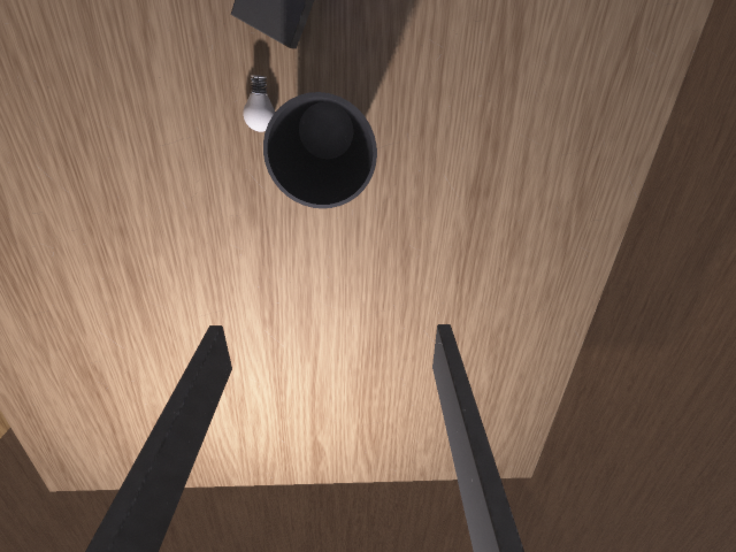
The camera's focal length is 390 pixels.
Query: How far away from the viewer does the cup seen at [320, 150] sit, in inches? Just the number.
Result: 14.6
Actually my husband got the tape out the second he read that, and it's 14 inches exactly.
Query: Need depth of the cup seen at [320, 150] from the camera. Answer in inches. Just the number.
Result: 14
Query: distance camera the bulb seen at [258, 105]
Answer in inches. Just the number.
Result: 12.5
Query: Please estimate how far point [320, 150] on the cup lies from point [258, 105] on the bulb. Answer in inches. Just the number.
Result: 2.5
